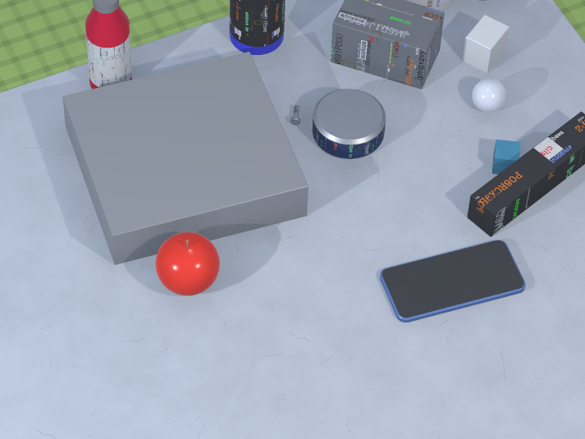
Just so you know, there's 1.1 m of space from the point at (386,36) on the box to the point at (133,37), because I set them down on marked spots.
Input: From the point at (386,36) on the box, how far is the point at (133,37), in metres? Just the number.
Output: 1.1
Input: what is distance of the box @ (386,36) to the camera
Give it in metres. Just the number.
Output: 2.59
